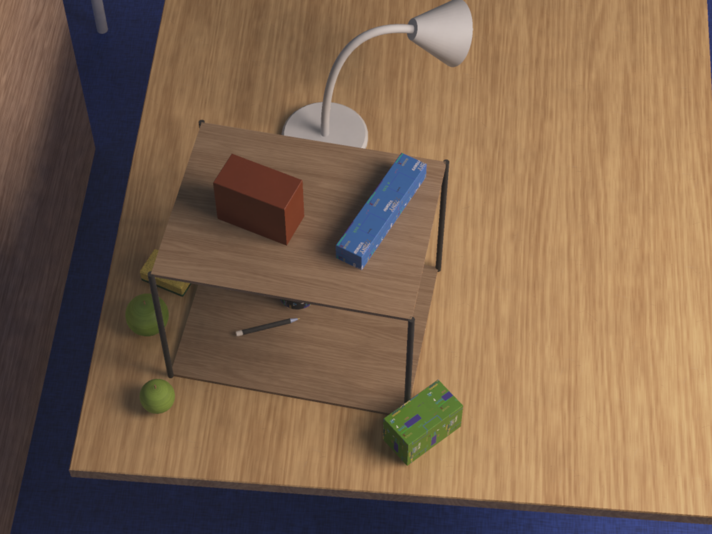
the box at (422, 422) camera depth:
2.6 m
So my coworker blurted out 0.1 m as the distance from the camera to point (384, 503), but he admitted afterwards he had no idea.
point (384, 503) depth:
3.4 m
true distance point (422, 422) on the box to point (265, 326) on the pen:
0.4 m
